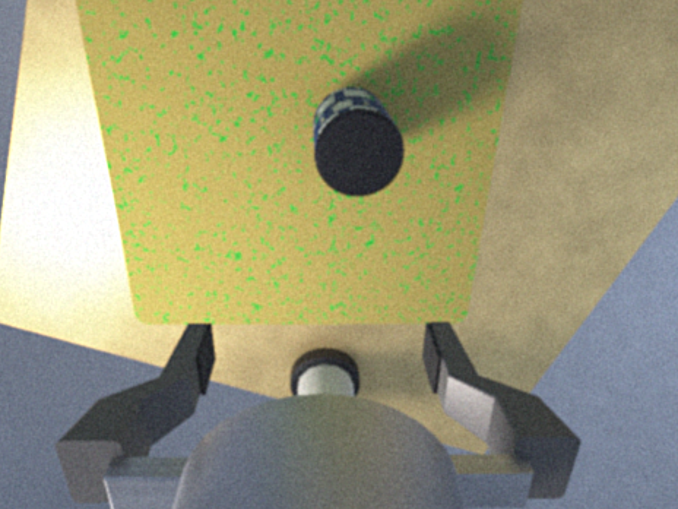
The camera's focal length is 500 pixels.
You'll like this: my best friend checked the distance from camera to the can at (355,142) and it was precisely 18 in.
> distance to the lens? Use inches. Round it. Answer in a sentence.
The distance from the camera to the can at (355,142) is 18 in.
